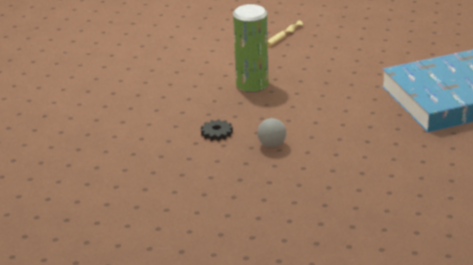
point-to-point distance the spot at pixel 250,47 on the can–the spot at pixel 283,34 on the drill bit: 21 cm
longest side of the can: 14 cm
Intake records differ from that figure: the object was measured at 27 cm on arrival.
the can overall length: 27 cm
